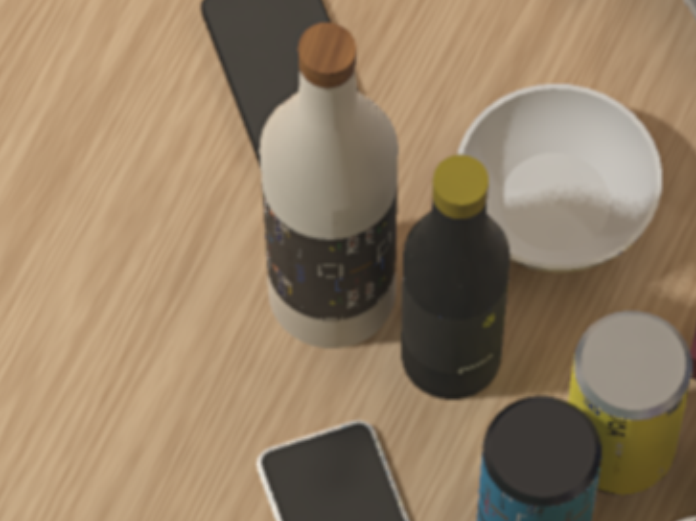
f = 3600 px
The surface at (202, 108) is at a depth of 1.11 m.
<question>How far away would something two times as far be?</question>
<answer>2.22 m.</answer>
